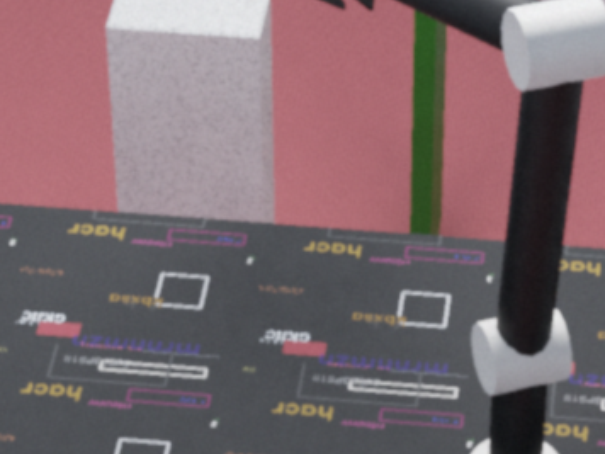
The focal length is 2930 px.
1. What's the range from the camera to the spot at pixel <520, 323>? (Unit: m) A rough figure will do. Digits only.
2.8
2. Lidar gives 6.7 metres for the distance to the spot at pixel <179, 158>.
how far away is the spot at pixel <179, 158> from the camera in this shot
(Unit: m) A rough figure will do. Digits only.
6.7
